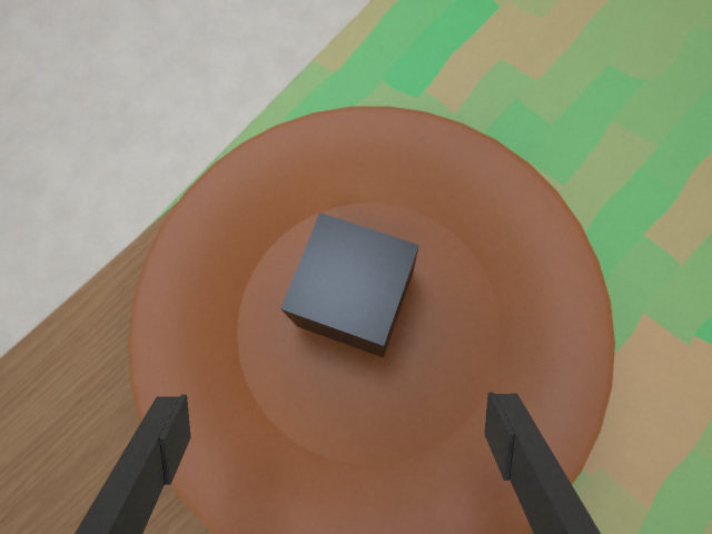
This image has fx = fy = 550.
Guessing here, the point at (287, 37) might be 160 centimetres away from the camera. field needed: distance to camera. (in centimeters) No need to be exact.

around 121 centimetres

